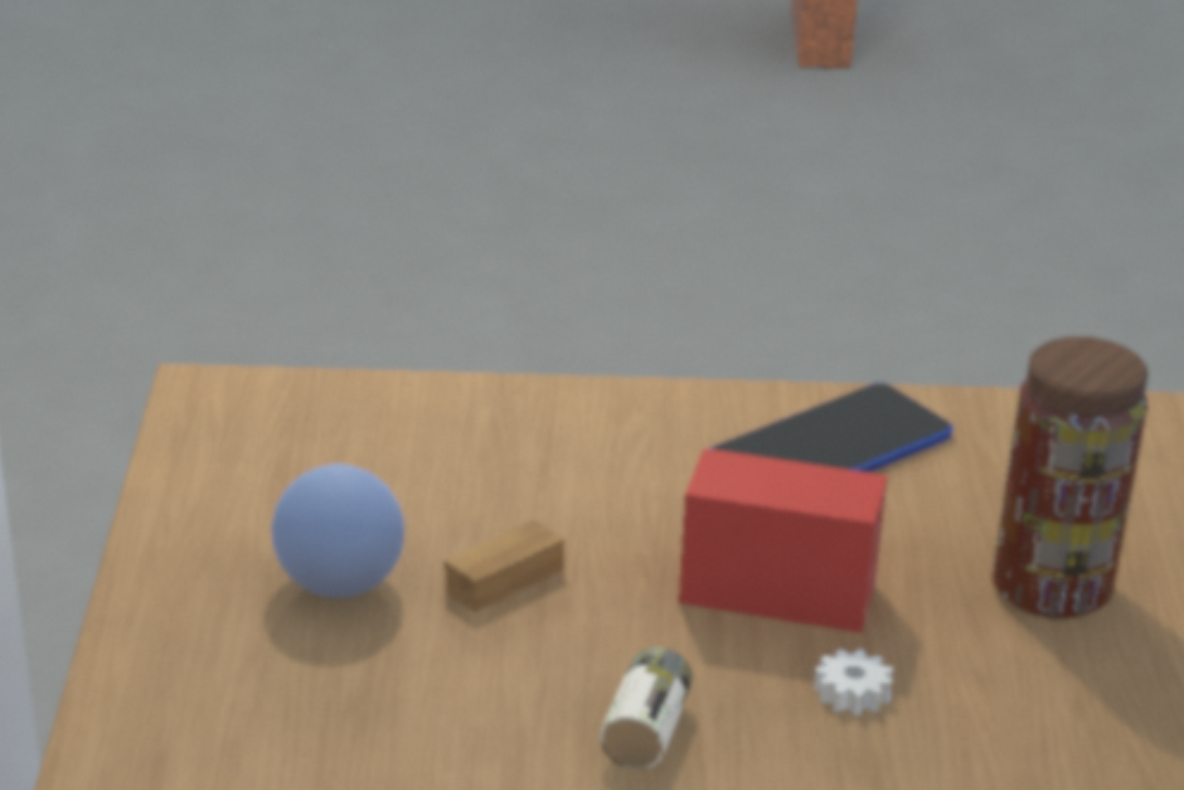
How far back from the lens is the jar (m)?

1.32

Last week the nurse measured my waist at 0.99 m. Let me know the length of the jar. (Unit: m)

0.15

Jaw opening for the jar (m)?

0.06

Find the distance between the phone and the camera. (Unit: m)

1.52

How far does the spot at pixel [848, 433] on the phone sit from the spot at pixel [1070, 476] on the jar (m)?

0.22

